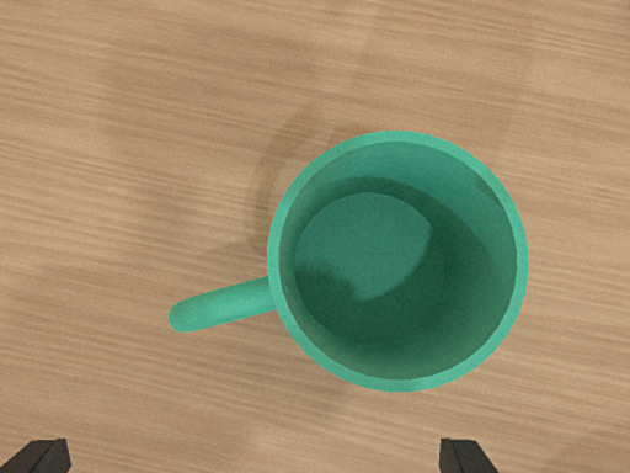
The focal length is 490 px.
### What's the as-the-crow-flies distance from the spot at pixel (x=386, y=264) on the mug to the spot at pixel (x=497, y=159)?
7 centimetres

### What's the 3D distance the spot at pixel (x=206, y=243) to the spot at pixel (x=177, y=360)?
5 centimetres

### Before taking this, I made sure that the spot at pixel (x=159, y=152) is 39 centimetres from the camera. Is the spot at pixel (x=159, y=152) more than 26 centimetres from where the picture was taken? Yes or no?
Yes

